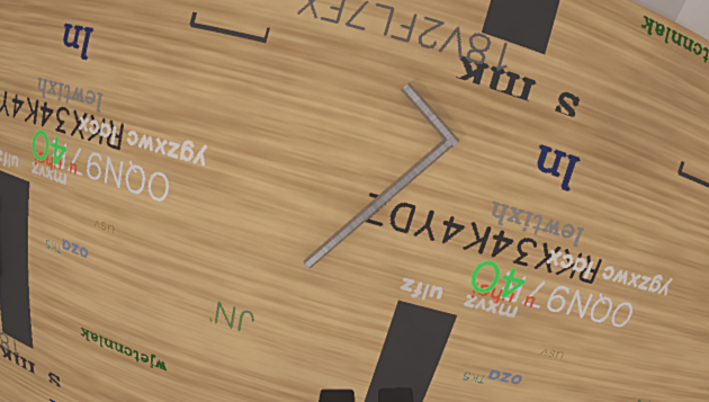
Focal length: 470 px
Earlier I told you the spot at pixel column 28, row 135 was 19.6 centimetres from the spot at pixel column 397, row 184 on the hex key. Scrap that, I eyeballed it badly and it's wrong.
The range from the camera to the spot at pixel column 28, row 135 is 16.8 centimetres.
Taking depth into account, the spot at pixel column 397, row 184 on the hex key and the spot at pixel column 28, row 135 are 15.6 centimetres apart.
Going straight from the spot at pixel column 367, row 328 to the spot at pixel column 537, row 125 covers 9.6 centimetres.
